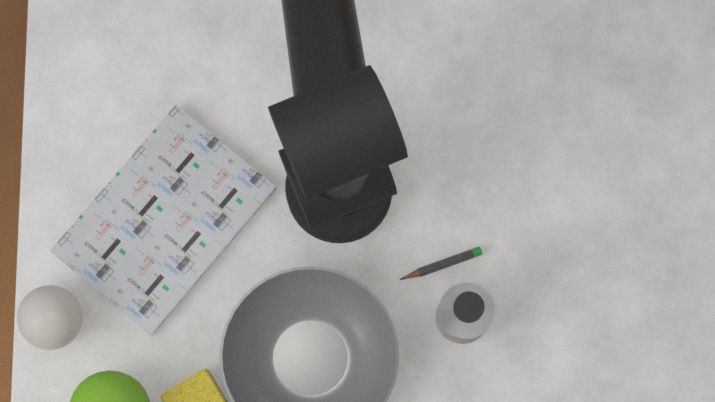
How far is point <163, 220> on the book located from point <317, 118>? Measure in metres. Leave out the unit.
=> 0.44
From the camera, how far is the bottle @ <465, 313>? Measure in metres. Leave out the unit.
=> 1.68
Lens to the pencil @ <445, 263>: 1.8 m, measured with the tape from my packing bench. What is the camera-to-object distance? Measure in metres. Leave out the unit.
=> 1.8
